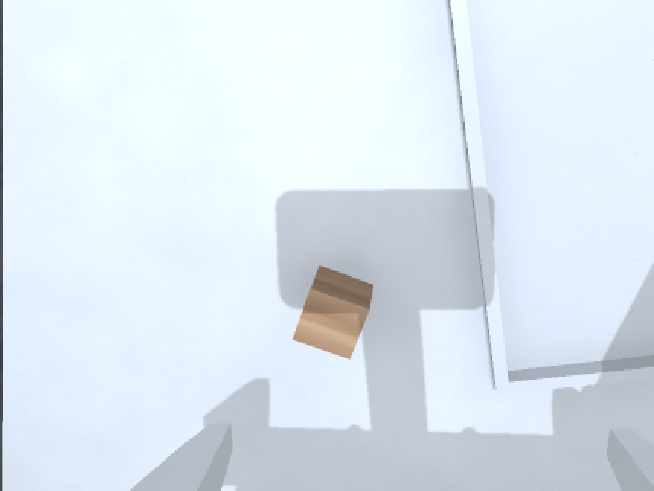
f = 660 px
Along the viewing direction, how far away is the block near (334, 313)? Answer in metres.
0.202 metres
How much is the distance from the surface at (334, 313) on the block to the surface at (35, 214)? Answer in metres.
0.106 metres
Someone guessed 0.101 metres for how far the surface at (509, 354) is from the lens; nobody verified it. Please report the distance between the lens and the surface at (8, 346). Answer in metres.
0.244 metres
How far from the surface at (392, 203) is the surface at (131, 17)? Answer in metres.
0.096 metres
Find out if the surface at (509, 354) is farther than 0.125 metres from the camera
yes
